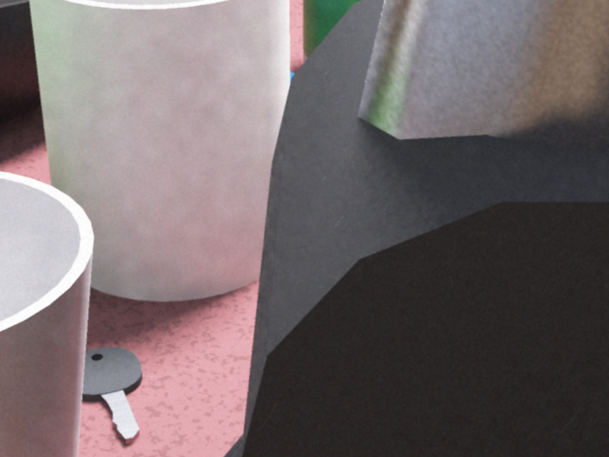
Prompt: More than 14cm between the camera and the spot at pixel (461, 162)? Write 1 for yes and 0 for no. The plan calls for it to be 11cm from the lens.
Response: 1

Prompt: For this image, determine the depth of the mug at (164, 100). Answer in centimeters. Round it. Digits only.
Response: 41

